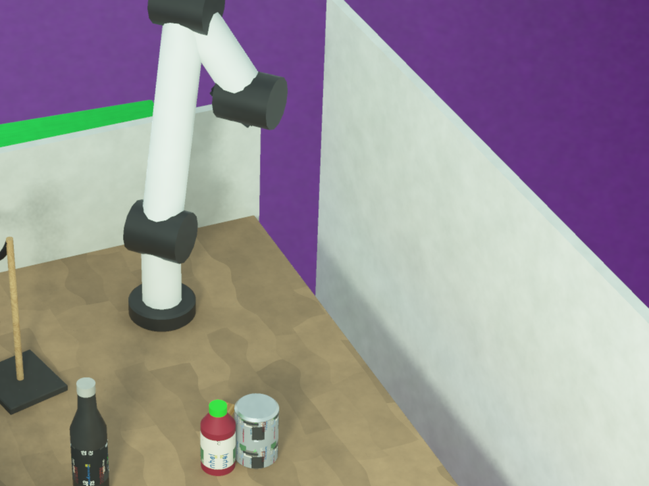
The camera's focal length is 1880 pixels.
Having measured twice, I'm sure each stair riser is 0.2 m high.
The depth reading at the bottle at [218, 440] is 3.1 m.
